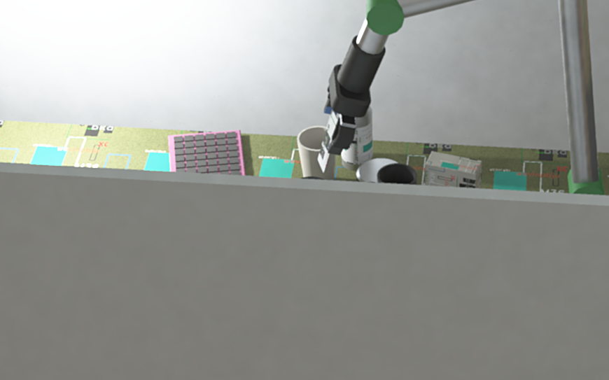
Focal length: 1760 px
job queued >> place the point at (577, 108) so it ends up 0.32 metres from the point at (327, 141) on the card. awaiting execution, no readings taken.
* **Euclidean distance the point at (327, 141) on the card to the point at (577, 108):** 0.39 metres
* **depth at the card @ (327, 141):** 2.69 metres
